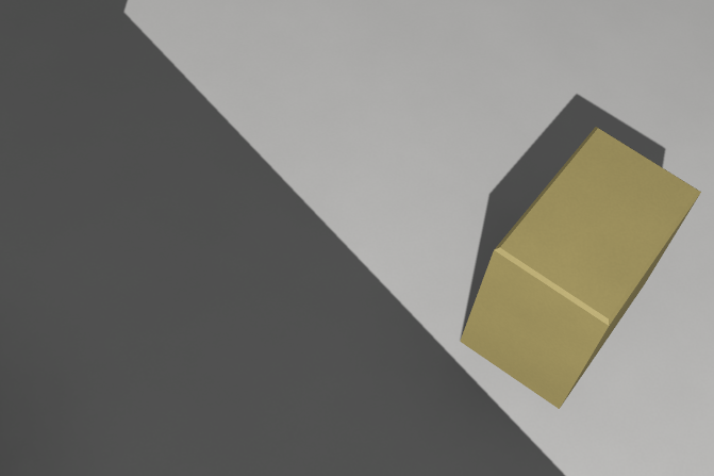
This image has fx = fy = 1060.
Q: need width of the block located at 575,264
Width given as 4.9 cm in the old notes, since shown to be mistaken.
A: 3.7 cm
